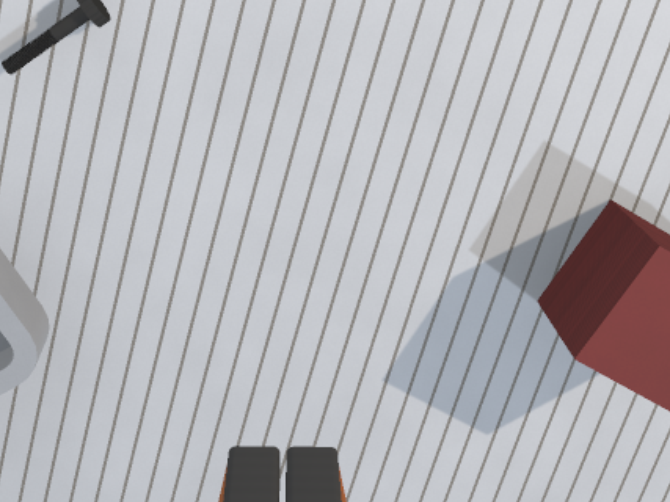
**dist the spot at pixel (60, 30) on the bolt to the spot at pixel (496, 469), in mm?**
218 mm

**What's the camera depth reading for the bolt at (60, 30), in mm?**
295 mm

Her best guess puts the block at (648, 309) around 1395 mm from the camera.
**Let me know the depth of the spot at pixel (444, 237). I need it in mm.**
339 mm

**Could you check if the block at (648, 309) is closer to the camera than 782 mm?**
yes

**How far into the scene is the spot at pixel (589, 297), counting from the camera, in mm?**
320 mm

